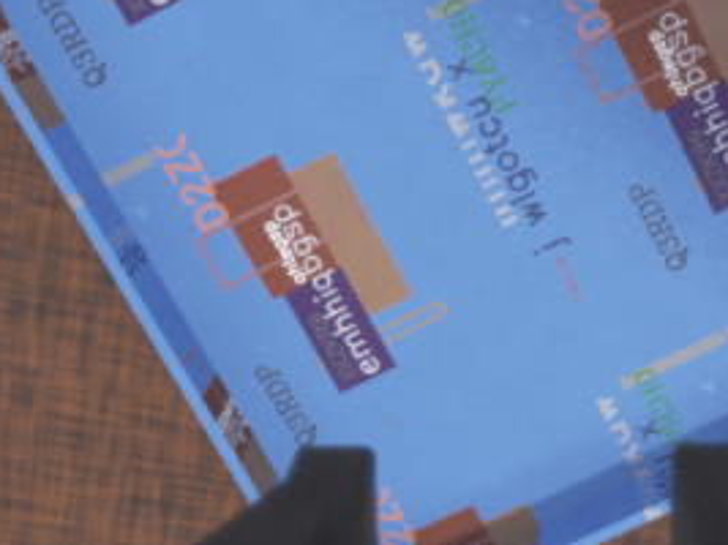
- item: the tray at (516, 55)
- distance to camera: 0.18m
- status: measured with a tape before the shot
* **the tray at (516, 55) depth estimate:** 0.18m
